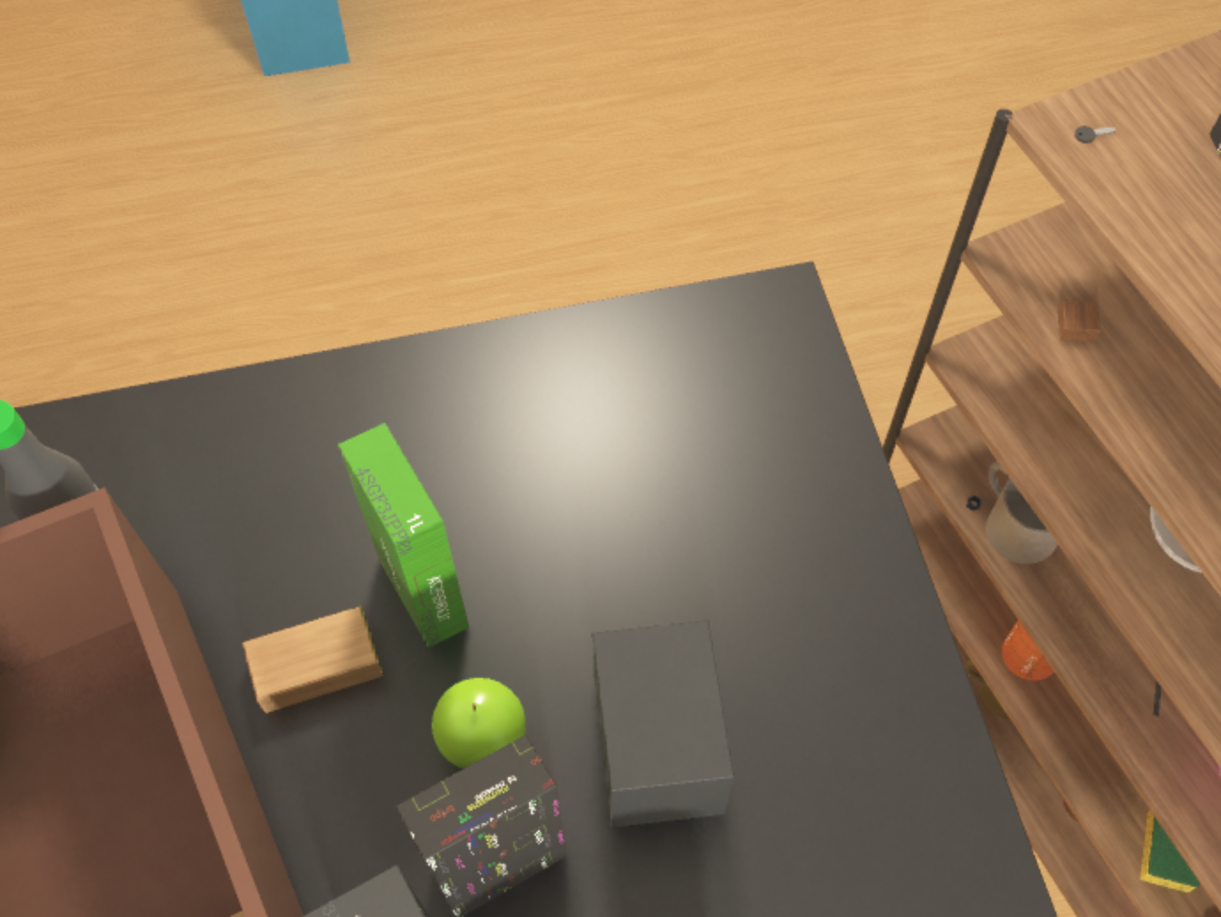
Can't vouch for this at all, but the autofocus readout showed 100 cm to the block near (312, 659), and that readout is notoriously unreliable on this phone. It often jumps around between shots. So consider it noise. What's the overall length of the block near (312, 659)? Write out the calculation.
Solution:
Depth ≈ 103.8 cm
Endpoints: (252, 678), (372, 641)
Size in the image = √((372 − 252)² + (678 − 641)²) = 126 px
Focal length ≈ 1290 px
Actual size = depth × size in the image / focal length = 103.8 × 126 / 1290 = 10.1 cm
